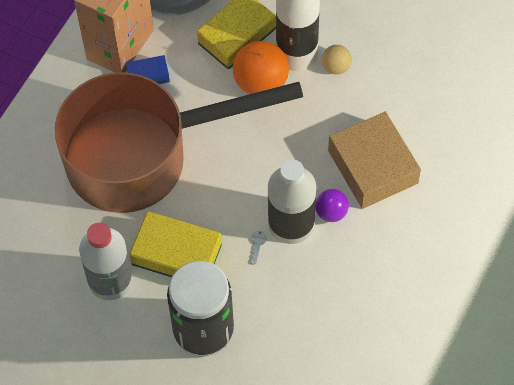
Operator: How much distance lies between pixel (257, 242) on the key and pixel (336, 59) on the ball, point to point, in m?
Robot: 0.29 m
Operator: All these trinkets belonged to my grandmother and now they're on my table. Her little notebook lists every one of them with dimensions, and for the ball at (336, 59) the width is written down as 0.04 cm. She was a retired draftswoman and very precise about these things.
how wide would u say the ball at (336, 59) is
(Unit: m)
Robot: 0.04 cm can't be right. It looks like about 0.04 m.
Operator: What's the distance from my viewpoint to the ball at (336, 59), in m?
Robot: 2.22 m
